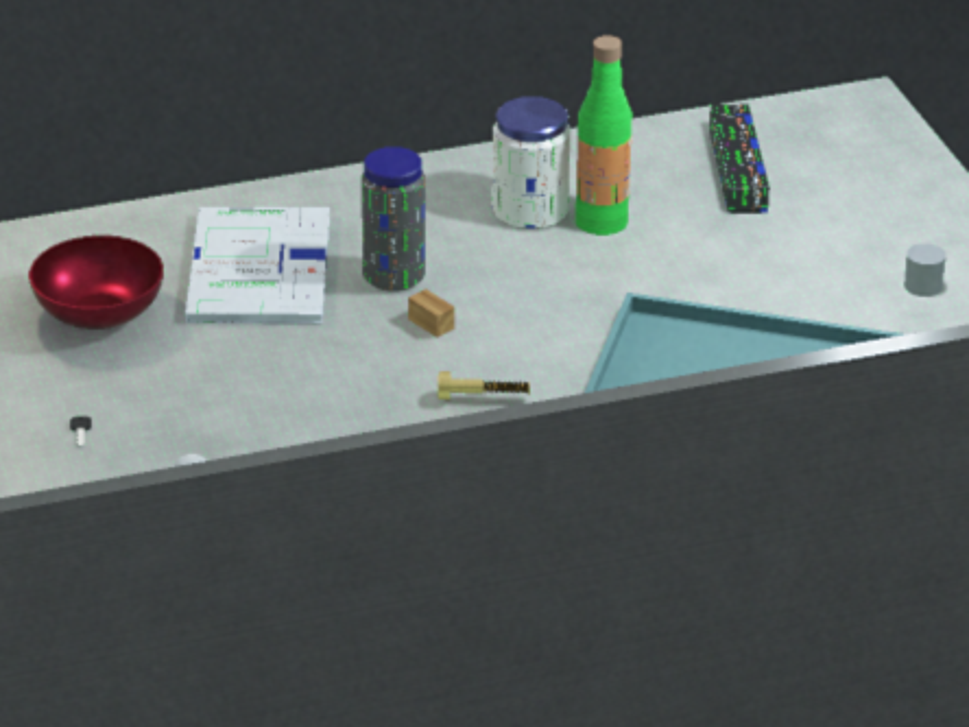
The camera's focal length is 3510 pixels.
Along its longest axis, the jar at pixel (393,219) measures 0.5 ft.
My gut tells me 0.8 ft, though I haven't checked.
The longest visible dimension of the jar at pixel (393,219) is 0.5 ft.
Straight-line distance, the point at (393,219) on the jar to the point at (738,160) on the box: 1.5 ft.
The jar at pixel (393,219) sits 12.5 ft from the camera.
